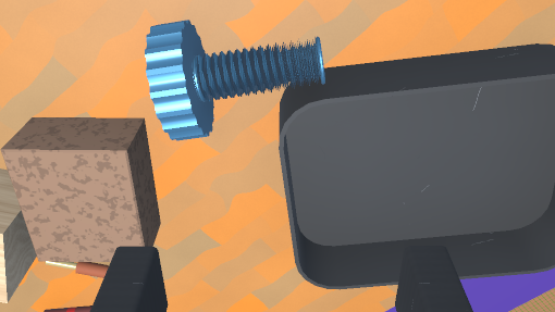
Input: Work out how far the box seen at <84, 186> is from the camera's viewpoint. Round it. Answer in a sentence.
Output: It's about 22cm away.
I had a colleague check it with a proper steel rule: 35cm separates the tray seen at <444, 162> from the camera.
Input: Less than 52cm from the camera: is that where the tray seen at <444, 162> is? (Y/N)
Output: Y
